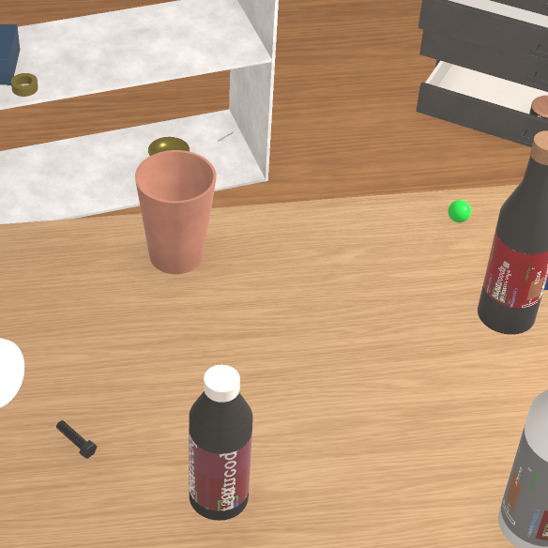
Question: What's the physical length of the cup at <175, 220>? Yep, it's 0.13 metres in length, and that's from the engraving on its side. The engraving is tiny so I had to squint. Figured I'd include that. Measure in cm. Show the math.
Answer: Real size = 13.0 cm (given)
No estimate is needed, so the answer is 13.0 cm.
